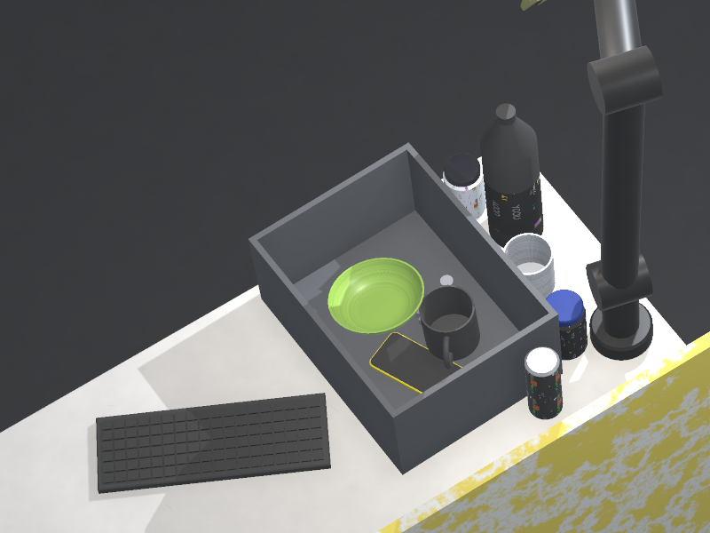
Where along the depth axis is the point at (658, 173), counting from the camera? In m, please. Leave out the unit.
5.98

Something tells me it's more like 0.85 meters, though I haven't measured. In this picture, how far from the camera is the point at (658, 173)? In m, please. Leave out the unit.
5.98

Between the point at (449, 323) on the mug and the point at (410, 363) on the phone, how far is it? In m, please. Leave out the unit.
0.09

